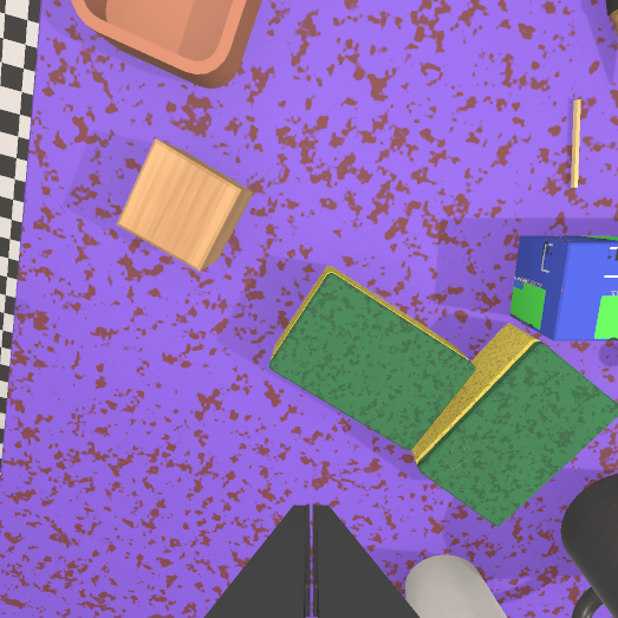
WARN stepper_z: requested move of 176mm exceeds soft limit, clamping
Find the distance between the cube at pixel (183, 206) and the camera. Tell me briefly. Depth: 189mm.
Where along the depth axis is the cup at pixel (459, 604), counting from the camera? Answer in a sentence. Its depth is about 242mm.
